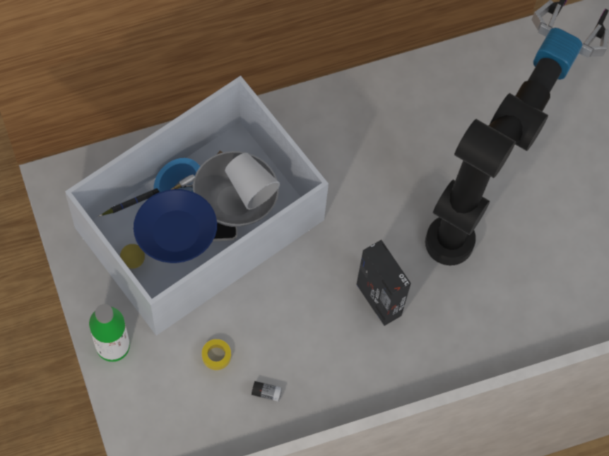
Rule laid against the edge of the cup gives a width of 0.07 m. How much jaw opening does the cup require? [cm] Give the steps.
True size ~ 7.0 cm (your figure)
There's nothing to calculate: the width is 7.0 cm.
